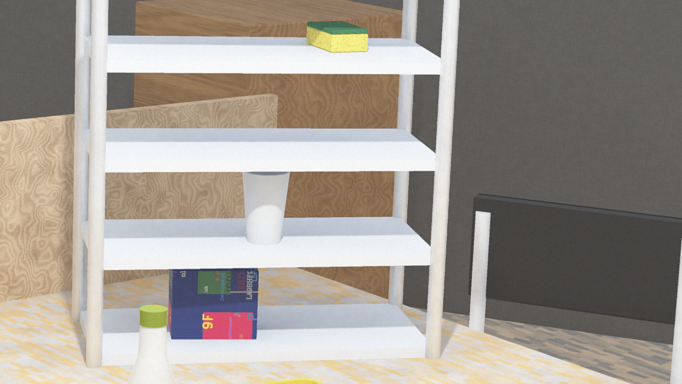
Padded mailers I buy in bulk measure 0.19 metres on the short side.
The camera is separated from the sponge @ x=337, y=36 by 2.77 metres.
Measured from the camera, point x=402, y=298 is 3.02 metres away.
